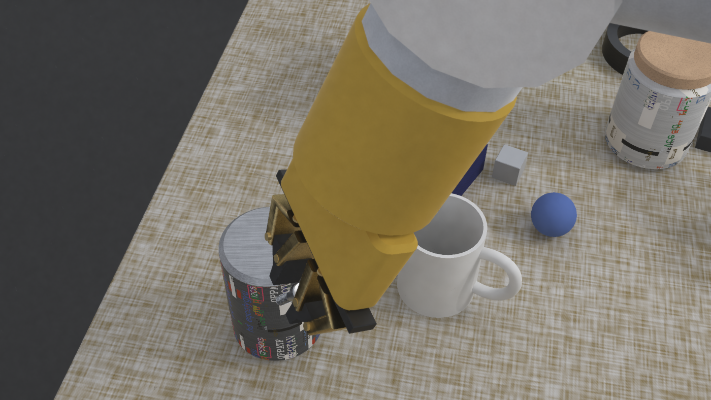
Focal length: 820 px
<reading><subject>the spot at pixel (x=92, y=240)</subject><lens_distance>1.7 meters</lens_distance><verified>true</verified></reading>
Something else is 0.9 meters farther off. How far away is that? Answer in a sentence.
That would be 2.6 meters.
